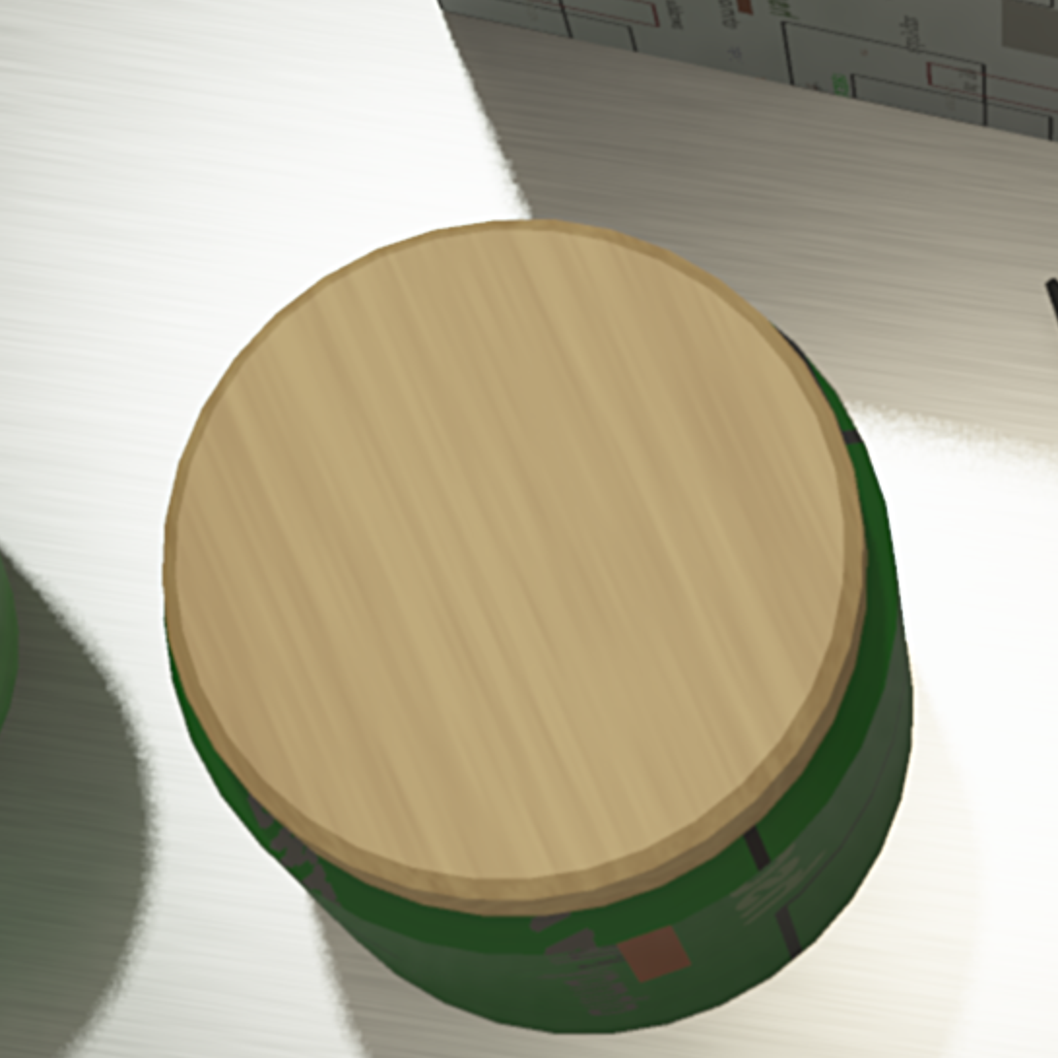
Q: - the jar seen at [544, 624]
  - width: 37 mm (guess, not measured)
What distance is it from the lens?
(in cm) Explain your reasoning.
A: Actual size ≈ 8.2 cm
Edges: (171, 676), (899, 581)
Apparent size = √((899 - 171)² + (676 - 581)²) = 734 px
Focal length ≈ 4330 px
Distance = focal length × actual size / apparent size = 4330 × 8.2 / 734 = 48.4 cm
